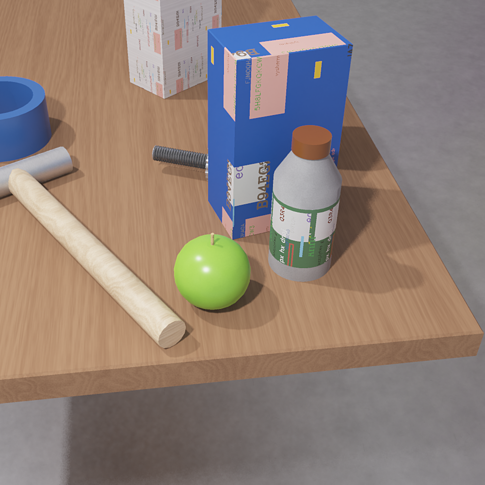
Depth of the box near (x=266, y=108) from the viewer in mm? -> 560 millimetres
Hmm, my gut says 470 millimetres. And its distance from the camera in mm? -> 560 millimetres
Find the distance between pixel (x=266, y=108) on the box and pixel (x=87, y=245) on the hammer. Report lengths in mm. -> 185 millimetres
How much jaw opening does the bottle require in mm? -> 53 millimetres
